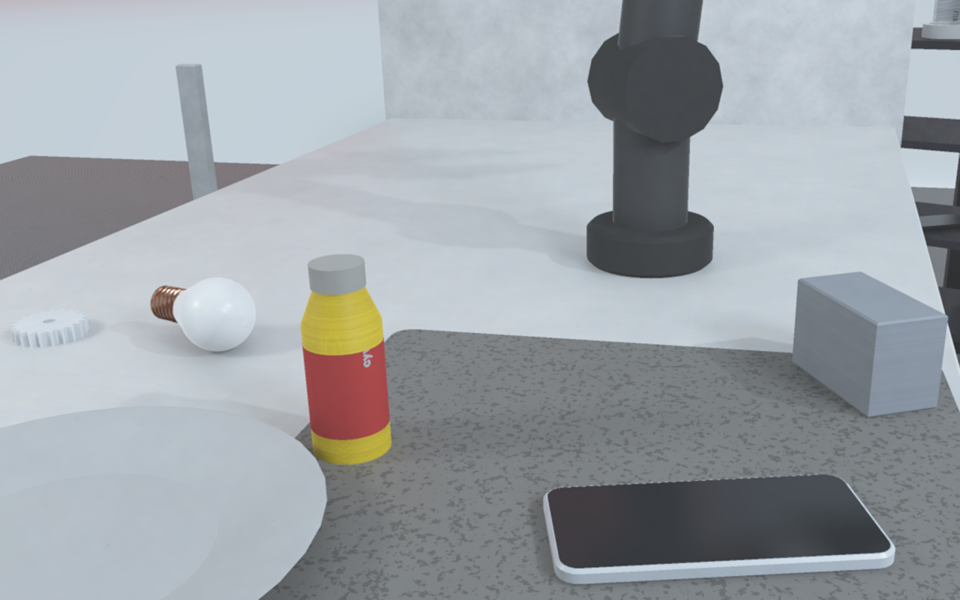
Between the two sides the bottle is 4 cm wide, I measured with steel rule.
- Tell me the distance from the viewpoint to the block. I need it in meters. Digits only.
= 0.521
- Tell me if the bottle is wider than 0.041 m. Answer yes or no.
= No
